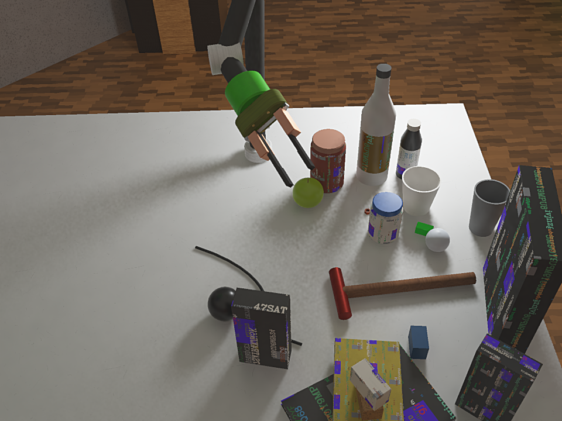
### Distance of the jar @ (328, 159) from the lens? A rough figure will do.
Approx. 132 centimeters

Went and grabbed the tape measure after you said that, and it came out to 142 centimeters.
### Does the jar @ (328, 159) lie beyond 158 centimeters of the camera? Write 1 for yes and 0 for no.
0

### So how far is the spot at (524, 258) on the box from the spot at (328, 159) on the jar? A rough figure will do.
Approx. 55 centimeters

